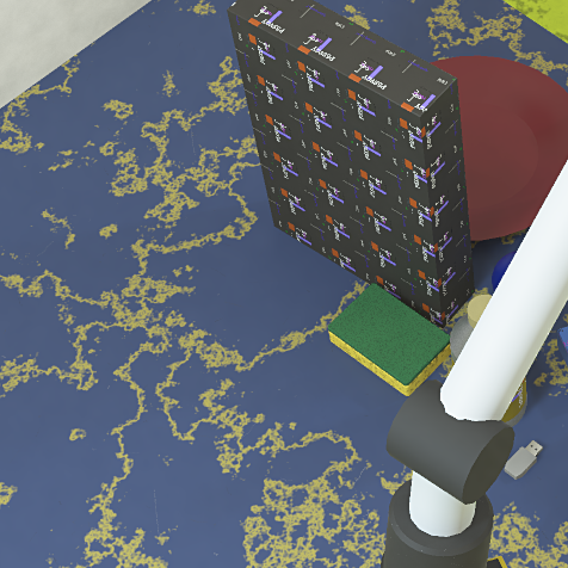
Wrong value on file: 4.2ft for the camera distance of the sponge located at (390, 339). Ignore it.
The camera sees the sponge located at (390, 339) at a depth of 5.8ft.
